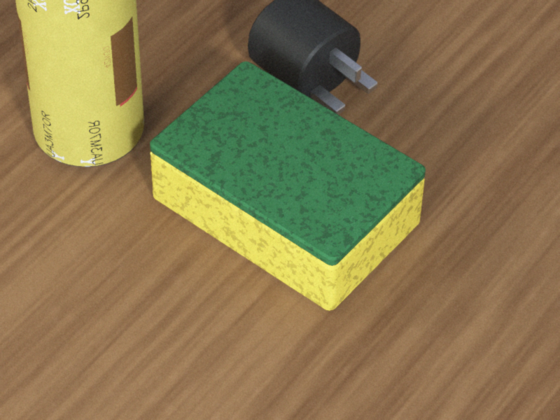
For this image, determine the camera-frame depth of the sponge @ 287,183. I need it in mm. 806 mm.
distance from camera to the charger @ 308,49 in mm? 863 mm.
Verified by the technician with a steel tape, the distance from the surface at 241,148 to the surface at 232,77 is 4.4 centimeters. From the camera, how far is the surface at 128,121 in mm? 843 mm.
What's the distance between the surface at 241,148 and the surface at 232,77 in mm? 44 mm.
